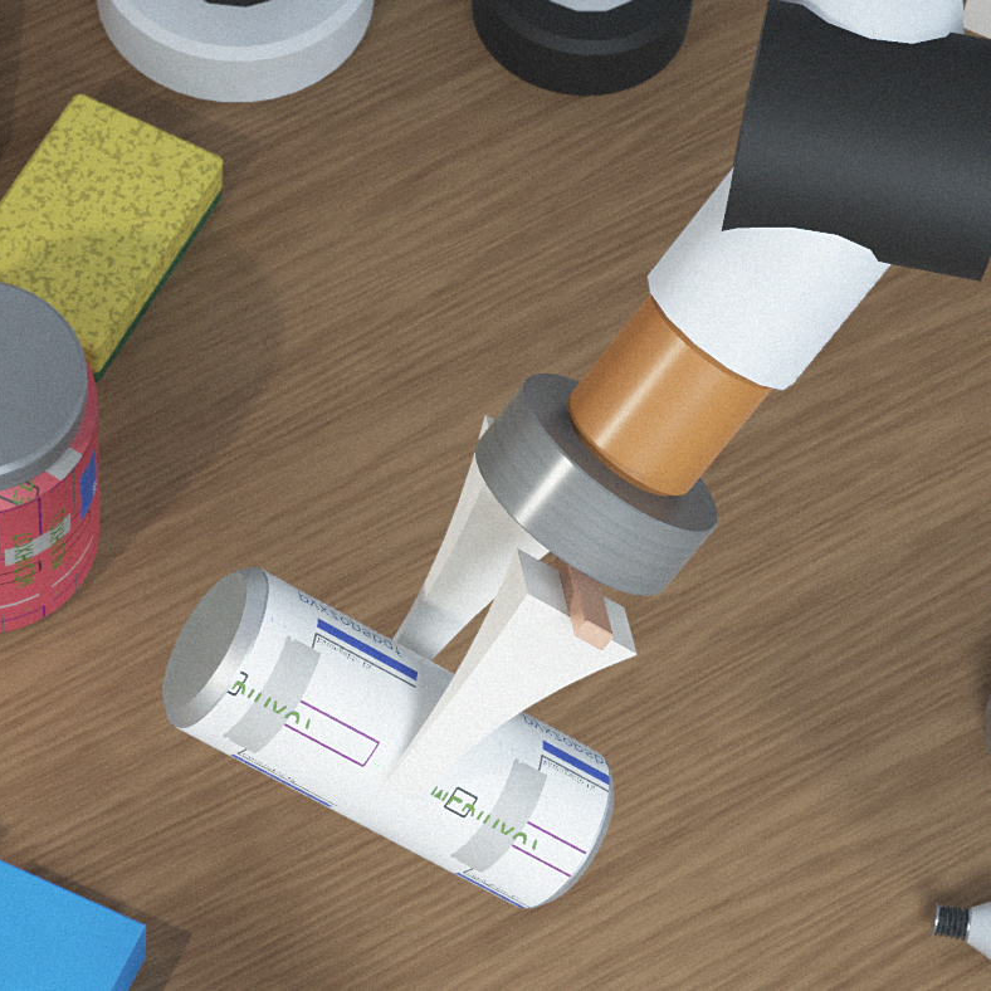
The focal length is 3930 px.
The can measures 5.2 centimetres across.
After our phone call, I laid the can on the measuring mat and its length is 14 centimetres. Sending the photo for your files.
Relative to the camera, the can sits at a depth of 114.6 centimetres.
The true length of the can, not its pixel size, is 14 centimetres.
